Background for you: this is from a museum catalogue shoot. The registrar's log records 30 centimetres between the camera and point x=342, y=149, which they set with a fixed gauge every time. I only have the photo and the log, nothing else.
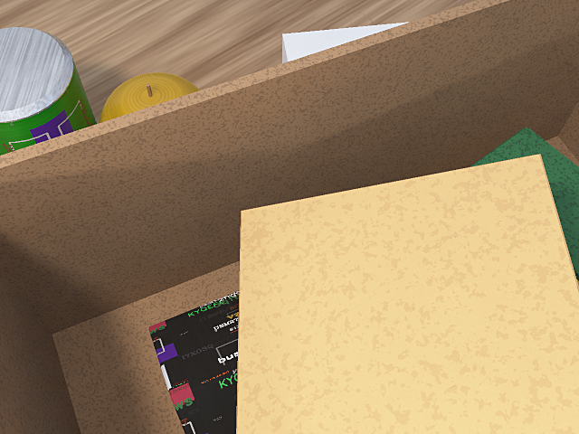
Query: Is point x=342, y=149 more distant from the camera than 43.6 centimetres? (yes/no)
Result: no
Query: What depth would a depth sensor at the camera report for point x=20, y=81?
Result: 29.7 centimetres
